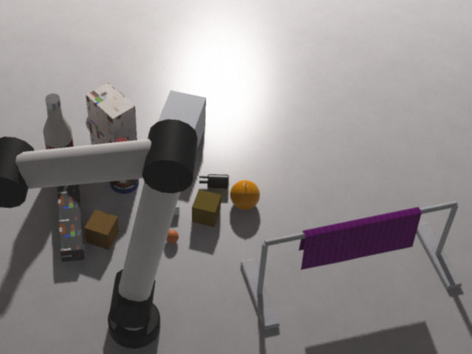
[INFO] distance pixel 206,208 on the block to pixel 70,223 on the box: 28cm.
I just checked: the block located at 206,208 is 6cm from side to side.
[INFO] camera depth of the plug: 209cm.
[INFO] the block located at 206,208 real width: 6cm.
